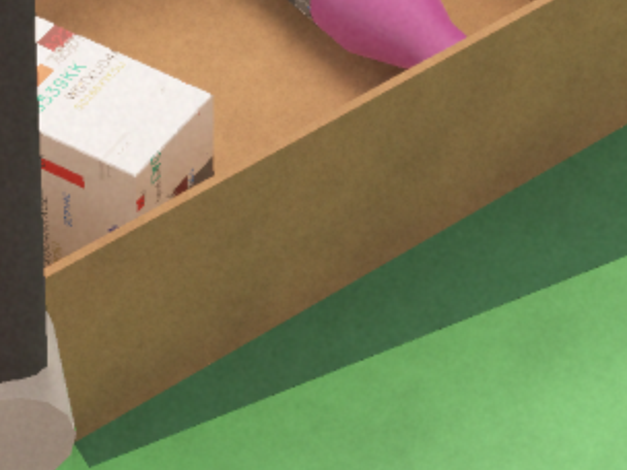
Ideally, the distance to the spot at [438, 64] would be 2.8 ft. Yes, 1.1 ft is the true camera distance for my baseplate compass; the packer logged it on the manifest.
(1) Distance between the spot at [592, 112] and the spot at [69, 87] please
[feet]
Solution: roughly 0.9 ft
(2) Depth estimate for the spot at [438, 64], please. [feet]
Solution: roughly 5.3 ft
